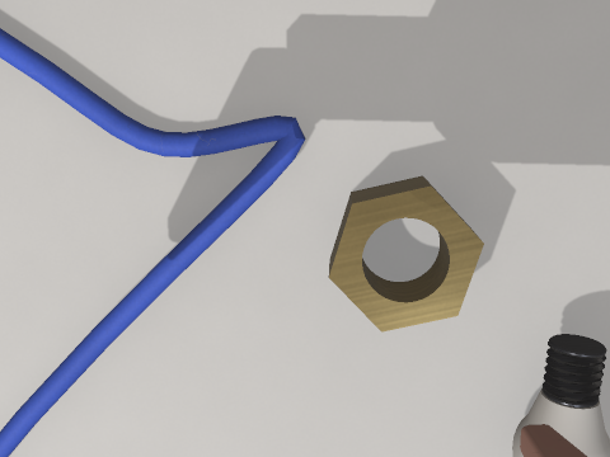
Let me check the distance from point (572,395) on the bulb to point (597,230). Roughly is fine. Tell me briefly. I'd say 4 cm.
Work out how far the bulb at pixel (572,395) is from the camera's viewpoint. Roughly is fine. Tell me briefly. About 17 cm from the camera.
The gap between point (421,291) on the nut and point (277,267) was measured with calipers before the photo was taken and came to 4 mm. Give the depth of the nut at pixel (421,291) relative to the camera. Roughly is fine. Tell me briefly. Looks like 17 cm.
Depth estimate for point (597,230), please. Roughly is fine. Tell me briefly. Estimated at 18 cm.
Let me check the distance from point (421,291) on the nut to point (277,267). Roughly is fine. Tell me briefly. It looks closer to 4 cm, so I'd double-check that 4 mm.
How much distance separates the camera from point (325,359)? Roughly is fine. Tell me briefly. Maybe 19 cm.
